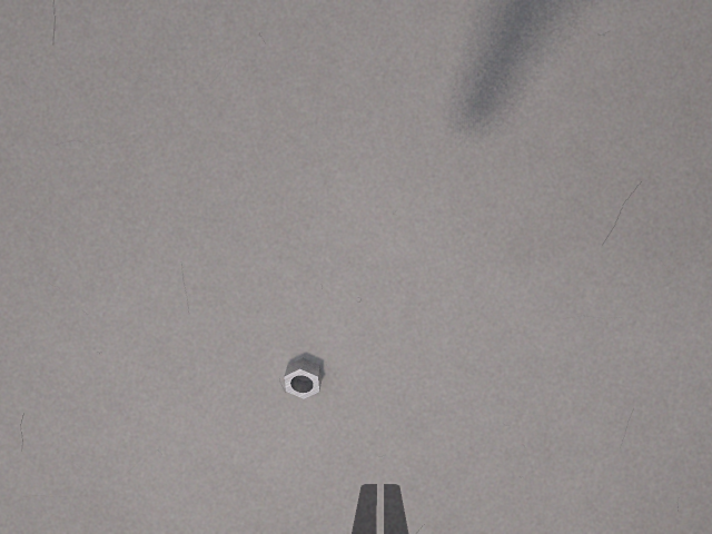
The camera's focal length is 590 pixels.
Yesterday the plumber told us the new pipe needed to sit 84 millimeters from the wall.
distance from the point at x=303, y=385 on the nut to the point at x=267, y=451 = 55 millimeters
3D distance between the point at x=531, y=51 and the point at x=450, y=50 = 29 millimeters
